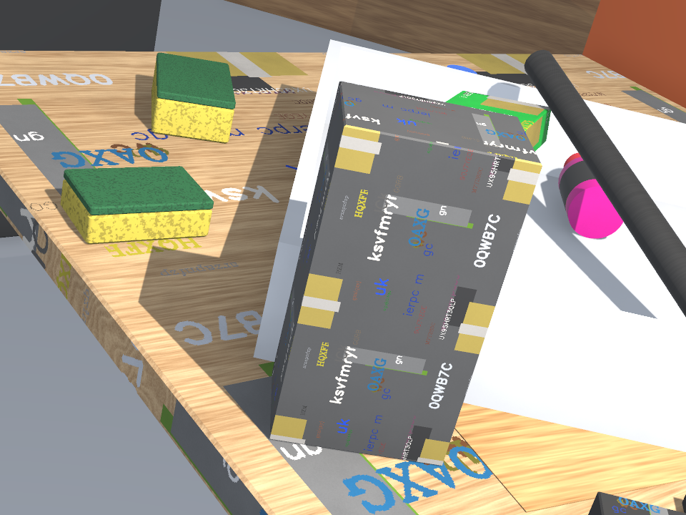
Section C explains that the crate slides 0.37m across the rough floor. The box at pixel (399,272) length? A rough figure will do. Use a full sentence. The longest visible dimension of the box at pixel (399,272) is 0.18m.
